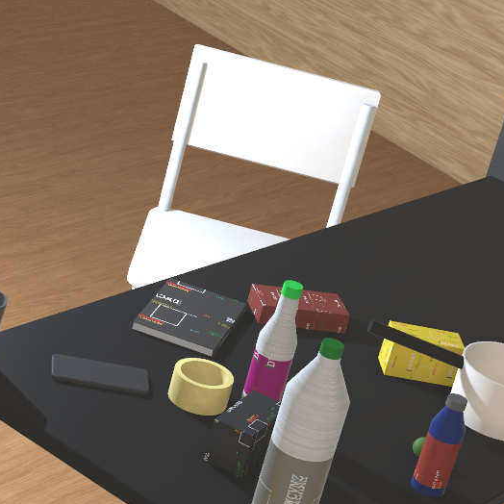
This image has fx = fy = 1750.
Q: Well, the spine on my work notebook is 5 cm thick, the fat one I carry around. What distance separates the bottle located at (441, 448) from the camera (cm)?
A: around 260 cm
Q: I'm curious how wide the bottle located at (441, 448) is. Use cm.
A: around 5 cm
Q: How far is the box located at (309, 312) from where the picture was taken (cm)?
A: around 304 cm
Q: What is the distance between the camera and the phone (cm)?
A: around 272 cm
